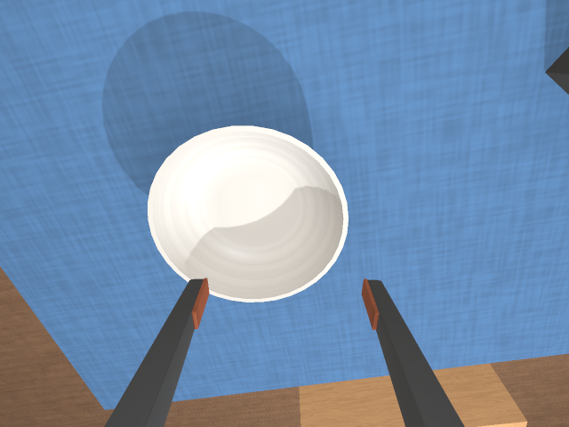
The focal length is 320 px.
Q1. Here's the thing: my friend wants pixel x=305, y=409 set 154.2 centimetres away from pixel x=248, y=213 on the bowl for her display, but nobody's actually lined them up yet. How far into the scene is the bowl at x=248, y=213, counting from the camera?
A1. Around 21.7 centimetres.

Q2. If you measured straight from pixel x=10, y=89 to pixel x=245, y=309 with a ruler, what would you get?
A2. Around 21.1 centimetres.

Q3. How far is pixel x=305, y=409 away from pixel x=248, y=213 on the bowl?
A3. Around 134.9 centimetres.

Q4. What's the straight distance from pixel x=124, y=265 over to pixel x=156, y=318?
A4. Around 5.5 centimetres.

